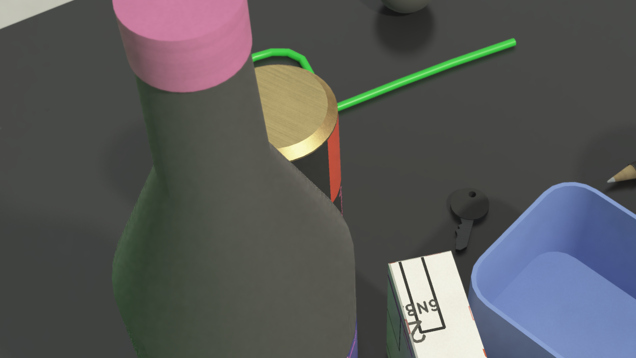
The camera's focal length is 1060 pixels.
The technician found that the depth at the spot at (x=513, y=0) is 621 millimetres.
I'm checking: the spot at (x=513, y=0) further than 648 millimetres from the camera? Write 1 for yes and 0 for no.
0
